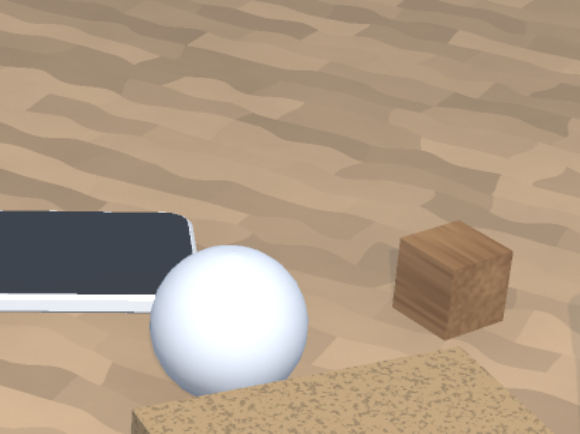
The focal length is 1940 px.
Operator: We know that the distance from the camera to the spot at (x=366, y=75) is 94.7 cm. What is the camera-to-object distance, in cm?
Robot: 94.7 cm
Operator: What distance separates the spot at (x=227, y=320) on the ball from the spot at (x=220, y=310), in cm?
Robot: 0.4 cm
